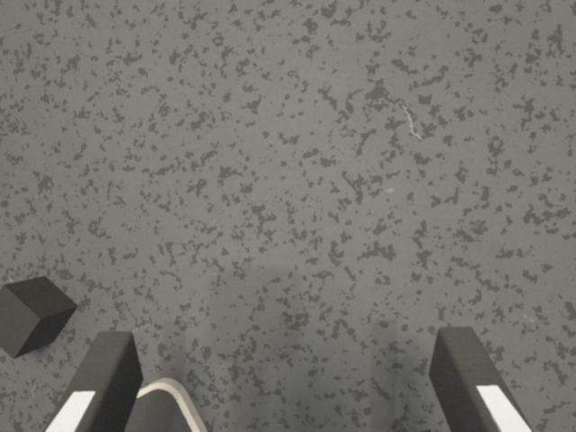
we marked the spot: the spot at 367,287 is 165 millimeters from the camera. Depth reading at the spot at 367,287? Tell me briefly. According to the information above, 165 millimeters.
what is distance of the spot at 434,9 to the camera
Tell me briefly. Depth: 157 millimeters.
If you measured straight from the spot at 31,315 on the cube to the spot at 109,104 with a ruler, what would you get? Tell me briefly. It comes to 97 millimeters.
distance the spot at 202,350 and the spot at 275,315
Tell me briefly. Straight line: 37 millimeters.
